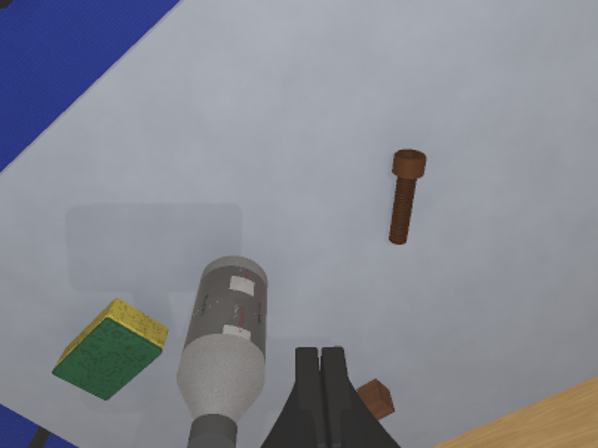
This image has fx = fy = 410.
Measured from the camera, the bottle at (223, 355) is 29 centimetres away.
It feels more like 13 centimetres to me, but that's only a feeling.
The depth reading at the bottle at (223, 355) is 29 centimetres.
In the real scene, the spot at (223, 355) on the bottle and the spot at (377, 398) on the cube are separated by 24 centimetres, point to point.
